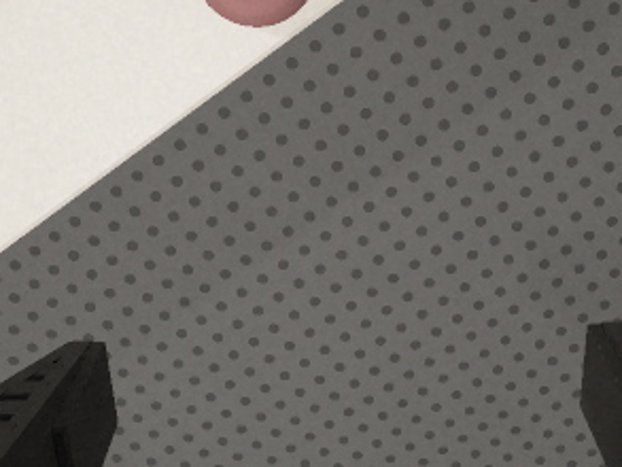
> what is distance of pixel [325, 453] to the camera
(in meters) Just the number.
1.299
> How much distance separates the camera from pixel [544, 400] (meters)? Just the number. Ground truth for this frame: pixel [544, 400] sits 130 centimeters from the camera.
1.3
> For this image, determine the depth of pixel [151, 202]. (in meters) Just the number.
1.158
